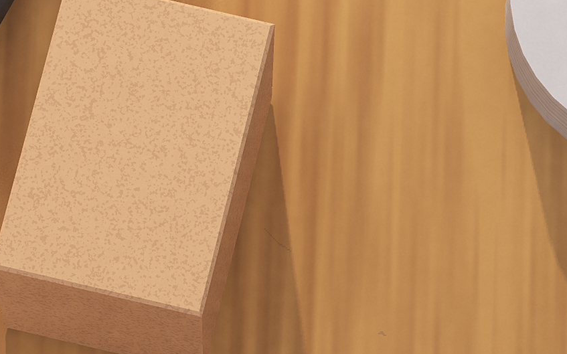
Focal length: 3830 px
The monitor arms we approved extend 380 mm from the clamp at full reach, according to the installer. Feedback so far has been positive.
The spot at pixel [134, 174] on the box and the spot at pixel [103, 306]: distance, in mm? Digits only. 29
